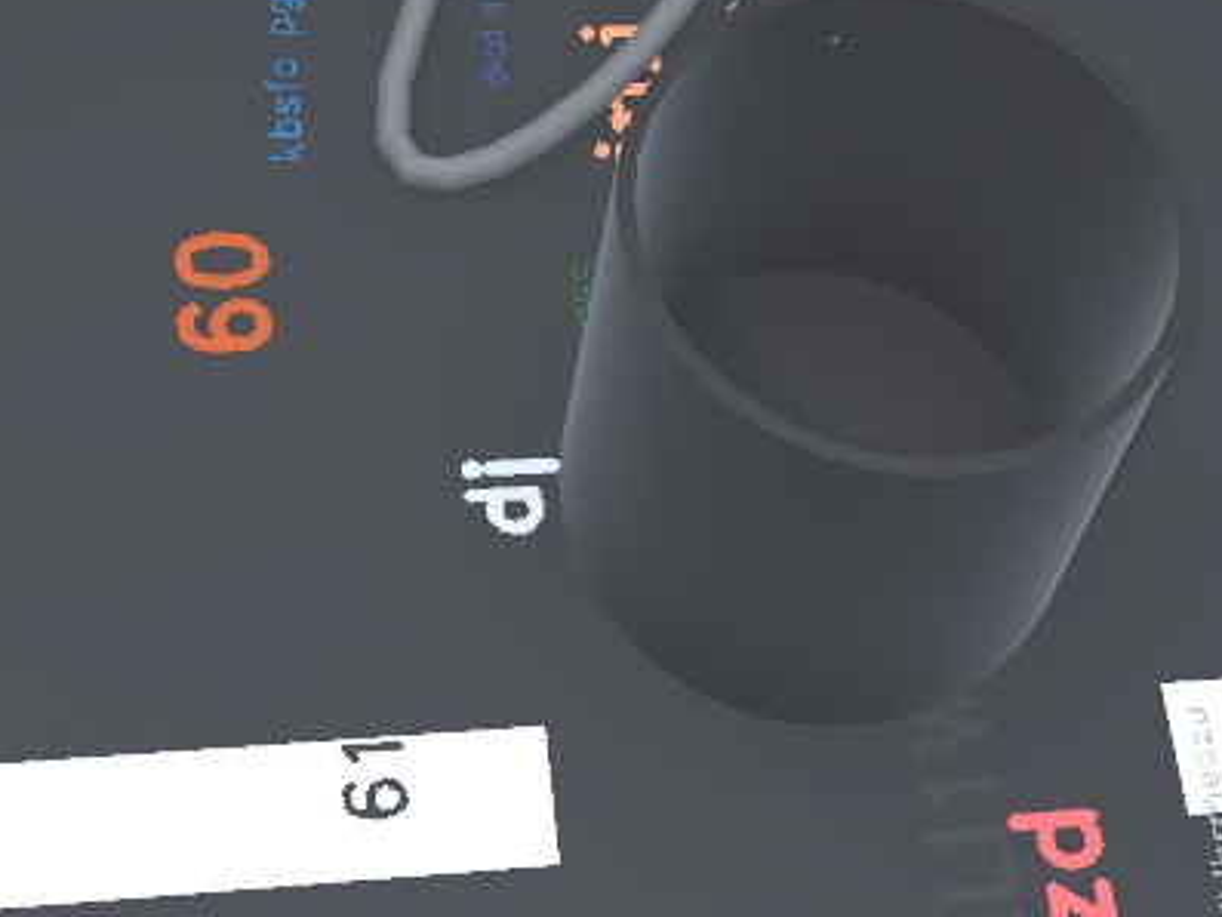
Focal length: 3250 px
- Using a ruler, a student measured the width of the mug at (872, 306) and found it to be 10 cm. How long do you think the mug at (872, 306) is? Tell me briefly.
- 14.5 cm end to end.
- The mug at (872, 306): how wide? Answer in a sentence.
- It's 10 cm, as stated.
